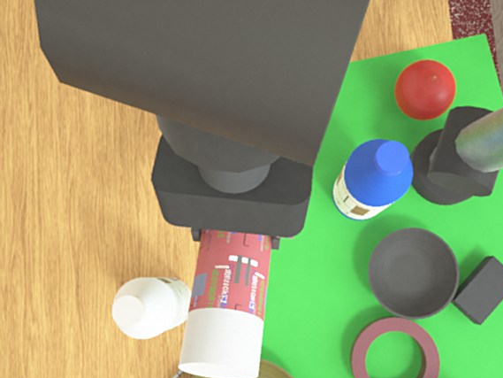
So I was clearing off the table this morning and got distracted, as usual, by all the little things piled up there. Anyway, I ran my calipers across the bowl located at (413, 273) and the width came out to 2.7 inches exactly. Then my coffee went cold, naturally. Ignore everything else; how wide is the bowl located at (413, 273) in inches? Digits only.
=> 2.7
